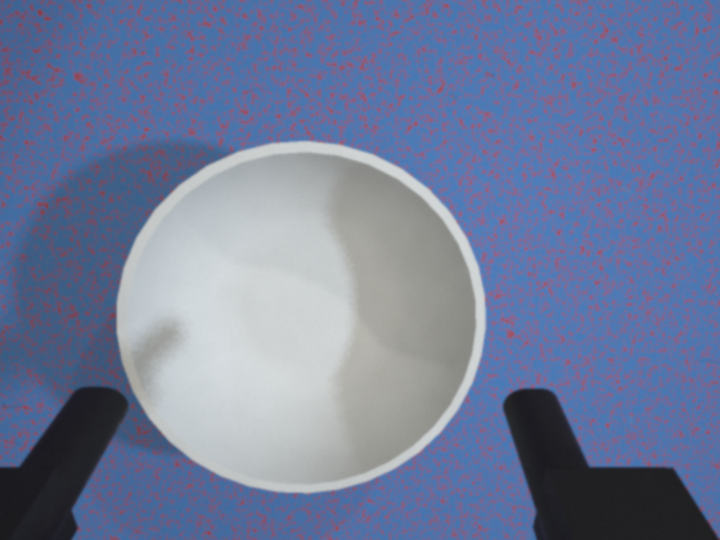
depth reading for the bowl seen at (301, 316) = 19cm
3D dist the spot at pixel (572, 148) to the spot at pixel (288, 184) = 10cm
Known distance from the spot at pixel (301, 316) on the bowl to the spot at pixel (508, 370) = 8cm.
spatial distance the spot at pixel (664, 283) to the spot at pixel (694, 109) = 6cm
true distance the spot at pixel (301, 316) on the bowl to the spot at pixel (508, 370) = 8cm
